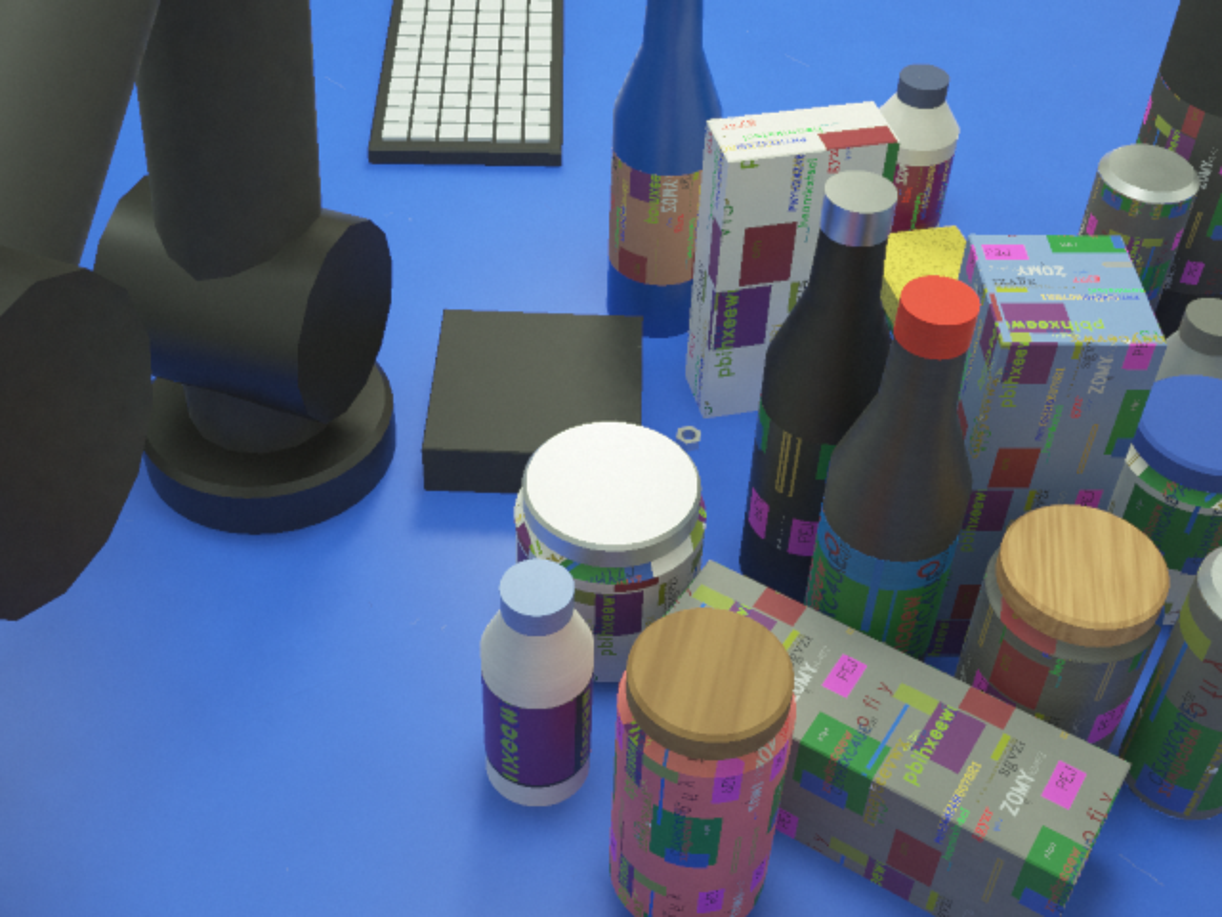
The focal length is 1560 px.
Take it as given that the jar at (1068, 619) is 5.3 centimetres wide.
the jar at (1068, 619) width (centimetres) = 5.3
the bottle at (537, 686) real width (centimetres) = 3.4
